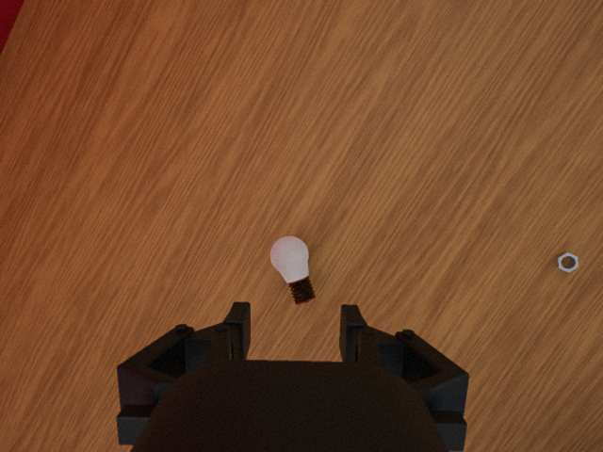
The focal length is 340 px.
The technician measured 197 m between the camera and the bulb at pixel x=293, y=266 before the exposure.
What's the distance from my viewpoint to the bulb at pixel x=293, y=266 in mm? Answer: It looks closer to 197 millimeters, so I'd double-check that 197 m.
